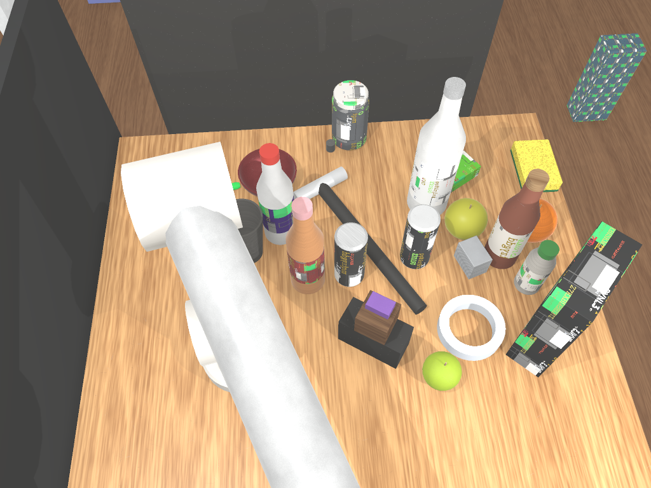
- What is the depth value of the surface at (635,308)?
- Approximately 2017 millimeters
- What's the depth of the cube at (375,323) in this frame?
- Approximately 848 millimeters
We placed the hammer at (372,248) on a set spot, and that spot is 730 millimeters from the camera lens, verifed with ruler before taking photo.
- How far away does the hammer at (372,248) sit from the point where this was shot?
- 730 millimeters
